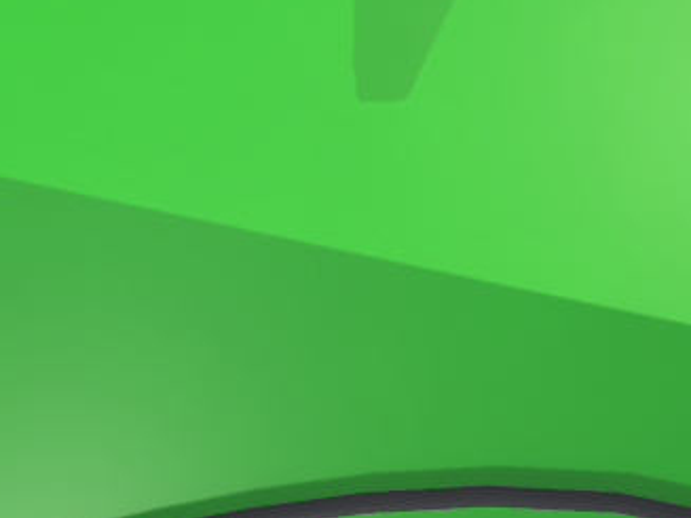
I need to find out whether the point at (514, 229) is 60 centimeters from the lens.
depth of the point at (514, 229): 14.2 centimeters
